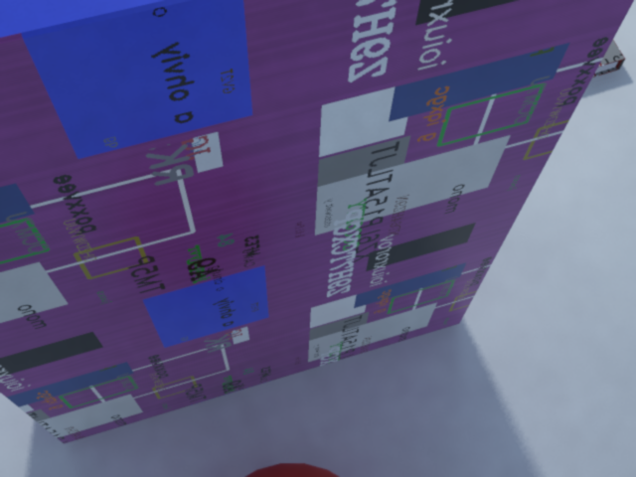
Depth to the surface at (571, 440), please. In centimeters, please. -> 42
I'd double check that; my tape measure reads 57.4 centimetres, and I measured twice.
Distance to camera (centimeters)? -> 57.4
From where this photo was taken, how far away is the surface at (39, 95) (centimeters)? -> 24.1
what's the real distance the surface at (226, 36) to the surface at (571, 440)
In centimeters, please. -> 43.5
